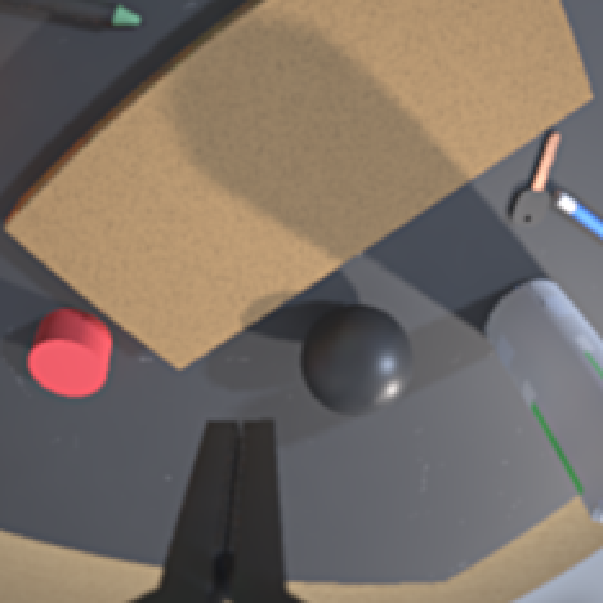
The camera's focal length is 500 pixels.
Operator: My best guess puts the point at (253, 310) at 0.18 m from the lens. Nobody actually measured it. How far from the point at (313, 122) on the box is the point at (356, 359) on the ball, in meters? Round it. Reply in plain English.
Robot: Roughly 0.1 m in a straight line.
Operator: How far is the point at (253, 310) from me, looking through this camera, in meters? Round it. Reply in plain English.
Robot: 0.21 m or so.
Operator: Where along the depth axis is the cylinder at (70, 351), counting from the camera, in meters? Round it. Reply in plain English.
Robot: About 0.21 m.
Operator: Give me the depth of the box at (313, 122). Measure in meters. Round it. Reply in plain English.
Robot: Approximately 0.16 m.
